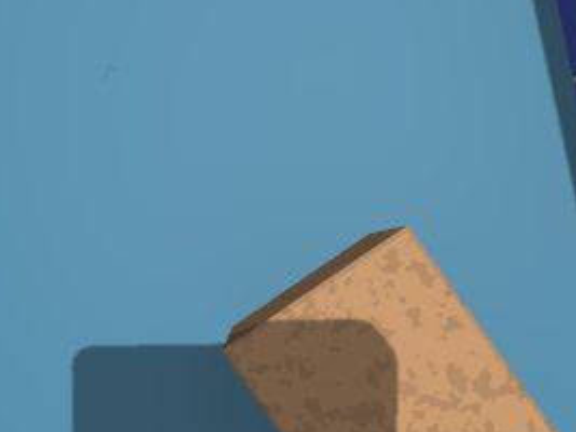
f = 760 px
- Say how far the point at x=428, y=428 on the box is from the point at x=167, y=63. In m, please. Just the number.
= 0.1
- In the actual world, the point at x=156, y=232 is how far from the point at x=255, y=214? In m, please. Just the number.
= 0.023
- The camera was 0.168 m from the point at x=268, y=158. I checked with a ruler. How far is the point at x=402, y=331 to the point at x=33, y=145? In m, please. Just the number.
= 0.093
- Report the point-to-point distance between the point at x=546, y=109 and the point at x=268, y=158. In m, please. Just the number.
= 0.056
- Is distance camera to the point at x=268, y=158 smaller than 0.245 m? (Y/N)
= Y
